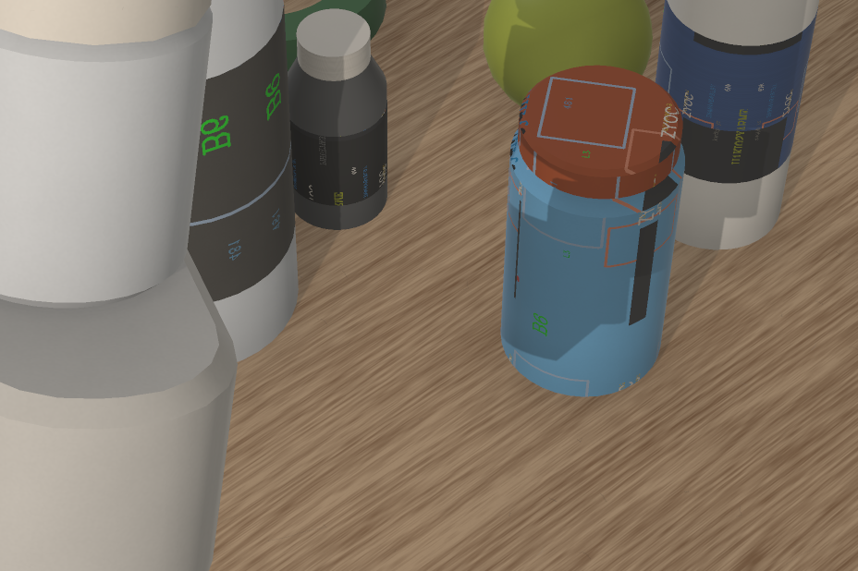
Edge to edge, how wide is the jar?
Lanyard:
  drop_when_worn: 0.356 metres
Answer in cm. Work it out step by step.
Distance: about 78.2 cm
Opposite edges: (506, 226), (675, 235)
Apparent span = sqrt((675 - 506)^2 + (235 - 226)^2) = 169 px
Focal length: about 2080 px
Physical span = distance * apparent span / focal length = 78.2 * 169 / 2080 = 6.4 cm
